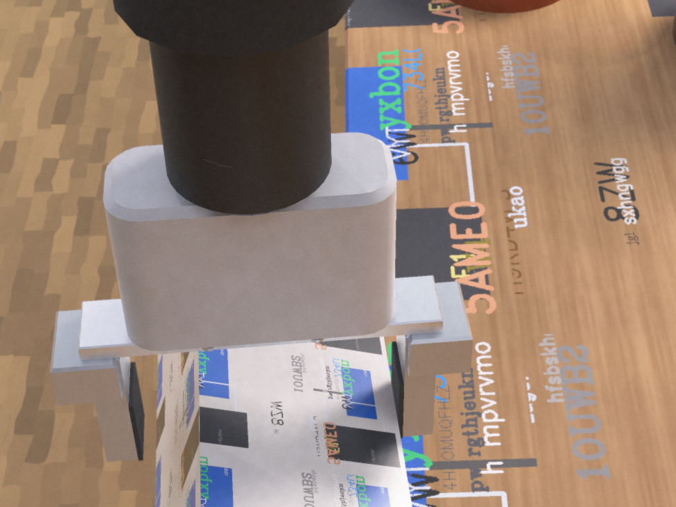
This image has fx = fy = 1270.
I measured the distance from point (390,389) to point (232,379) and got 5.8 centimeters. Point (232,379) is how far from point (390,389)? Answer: 5.8 centimeters.
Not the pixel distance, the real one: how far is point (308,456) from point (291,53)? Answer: Approximately 14.9 centimeters.
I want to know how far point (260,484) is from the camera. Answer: Approximately 40.1 centimeters.
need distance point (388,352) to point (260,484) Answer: Approximately 23.4 centimeters.
